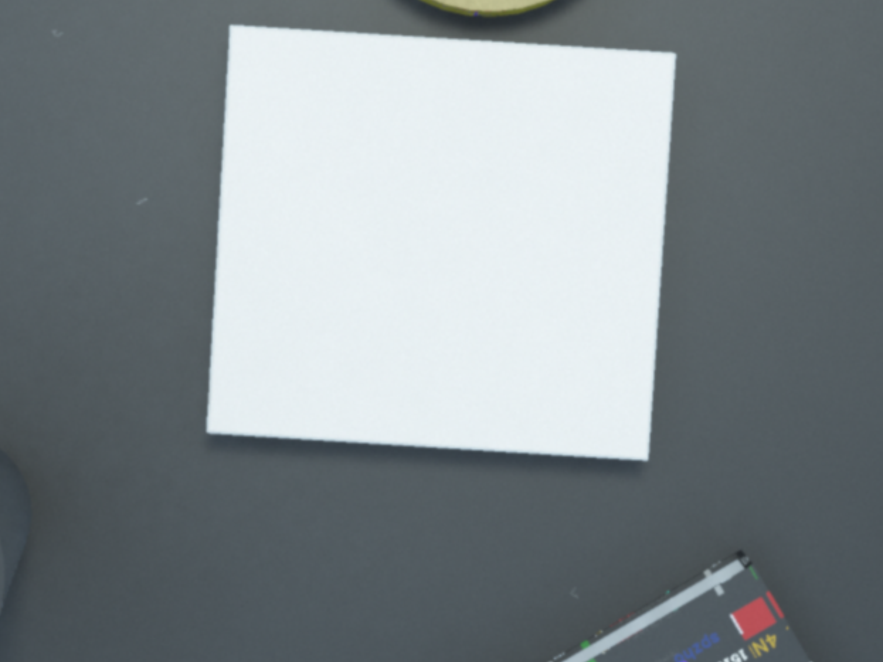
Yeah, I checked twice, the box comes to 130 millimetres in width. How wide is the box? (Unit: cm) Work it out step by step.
Physical span ≈ 13.0 cm (as stated)
There's nothing to calculate: the width is 13.0 cm.
